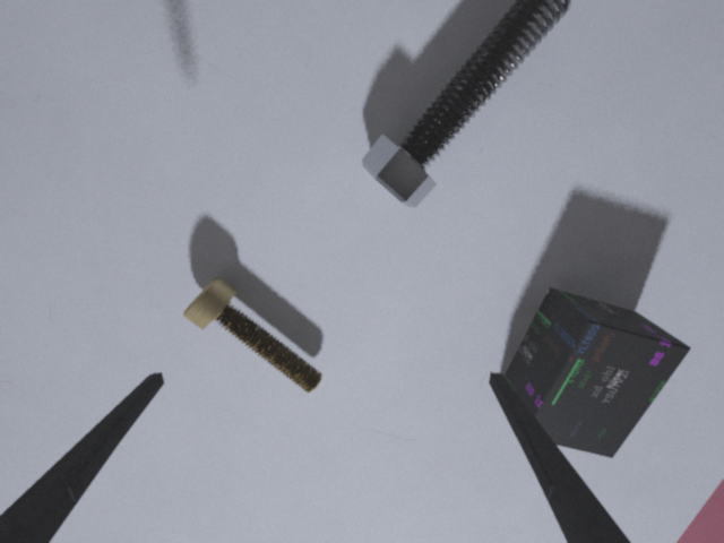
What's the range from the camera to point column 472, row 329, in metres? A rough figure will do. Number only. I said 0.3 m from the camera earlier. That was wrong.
0.18
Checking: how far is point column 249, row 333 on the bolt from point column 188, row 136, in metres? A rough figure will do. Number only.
0.09
